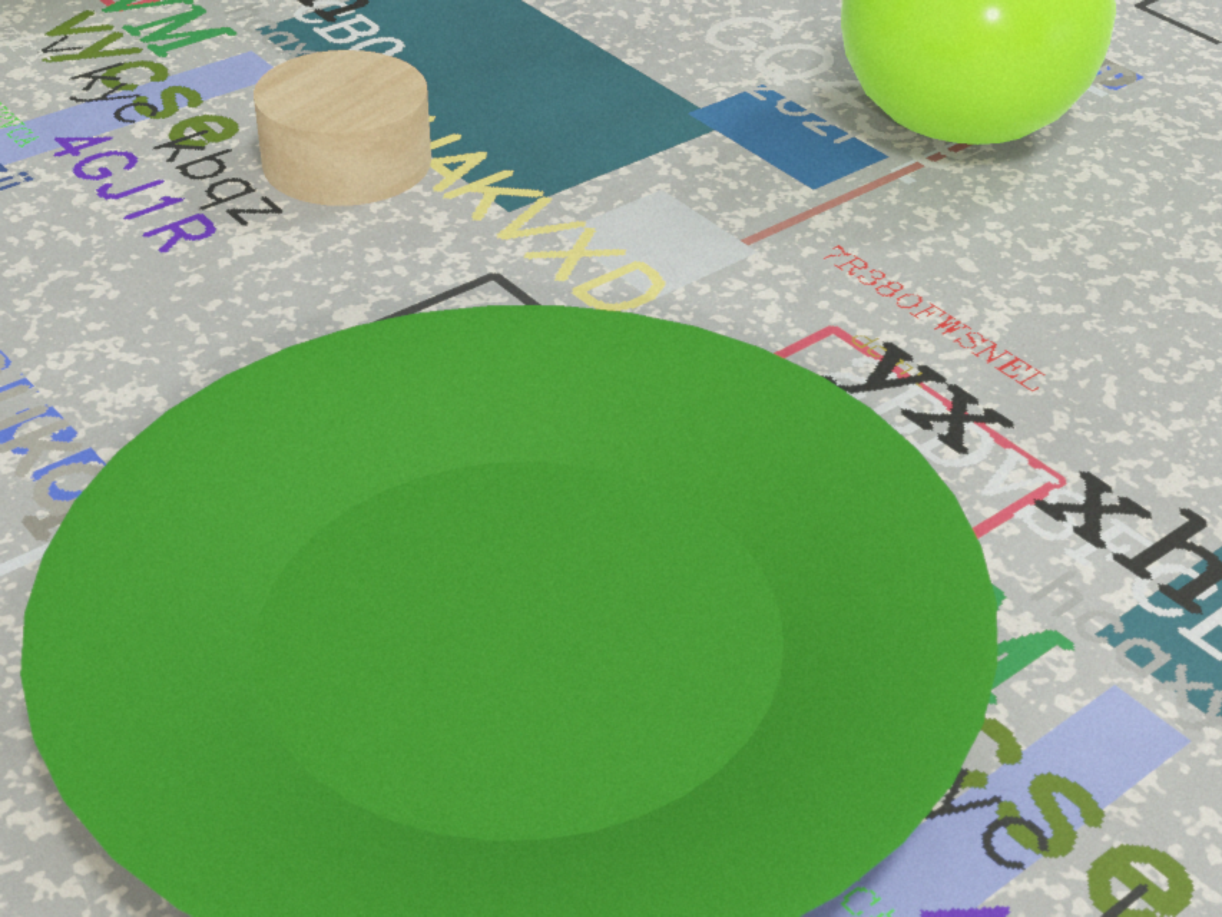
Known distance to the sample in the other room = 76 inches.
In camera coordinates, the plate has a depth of 13.1 inches.
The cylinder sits 17.2 inches from the camera.
